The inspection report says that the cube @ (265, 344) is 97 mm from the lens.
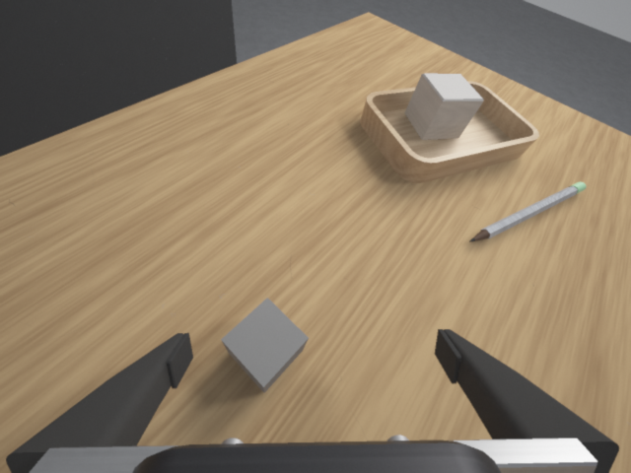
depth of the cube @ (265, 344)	97 mm
